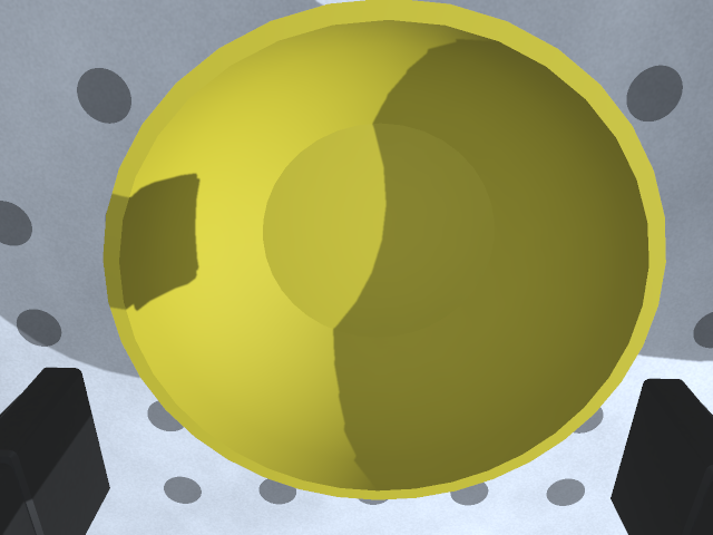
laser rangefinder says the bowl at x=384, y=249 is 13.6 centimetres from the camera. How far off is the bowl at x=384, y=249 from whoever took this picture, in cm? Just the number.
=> 13.6
